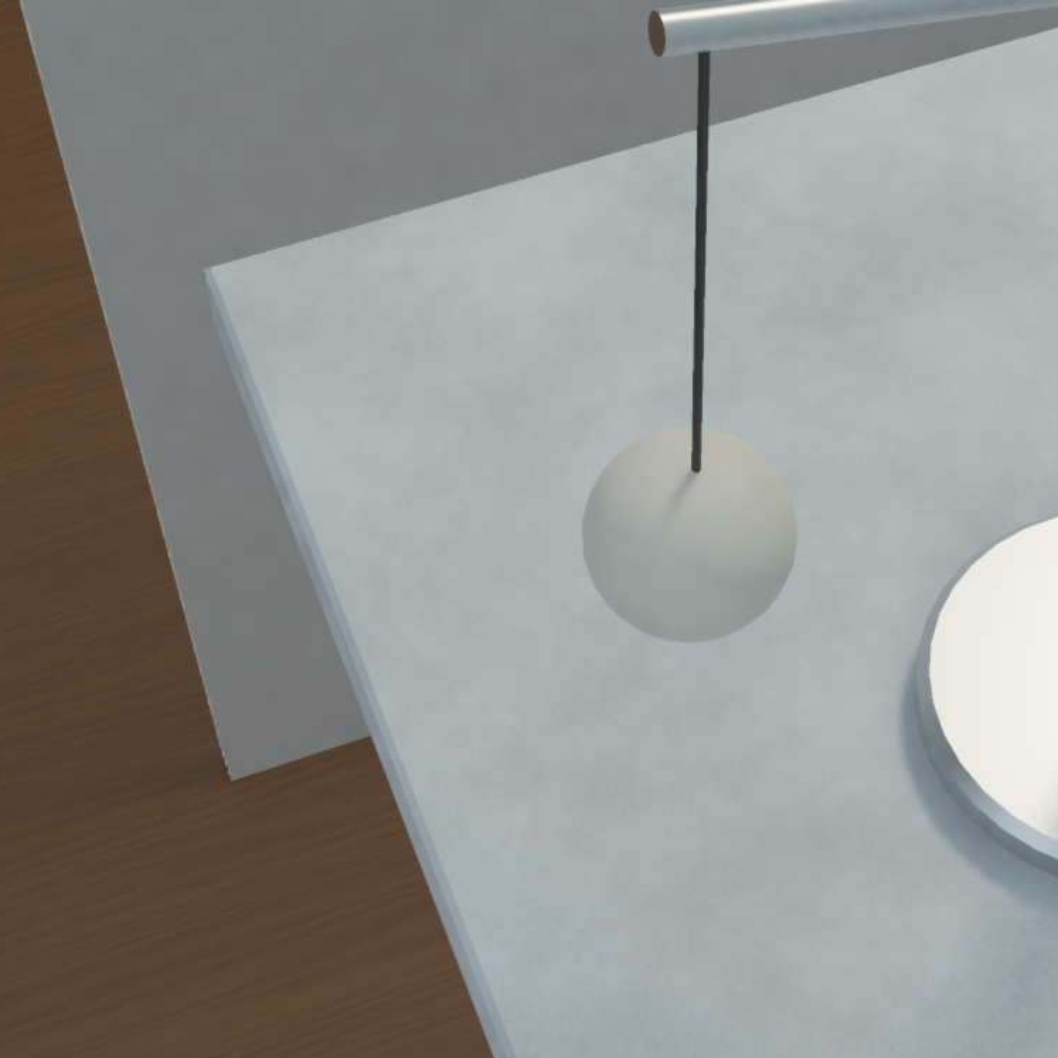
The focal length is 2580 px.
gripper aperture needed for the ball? Around 4.2 cm
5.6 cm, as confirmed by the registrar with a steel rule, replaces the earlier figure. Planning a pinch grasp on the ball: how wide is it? 5.6 cm
